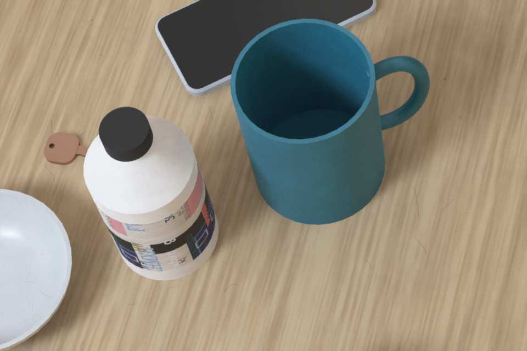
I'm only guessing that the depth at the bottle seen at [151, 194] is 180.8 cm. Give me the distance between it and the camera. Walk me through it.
Physical size ≈ 6.7 cm
Edges: (101, 216), (199, 168)
Apparent size = √((199 − 101)² + (216 − 168)²) = 109 px
Focal length ≈ 1530 px
Depth = focal length × physical size / apparent size = 1530 × 6.7 / 109 = 94.0 cm
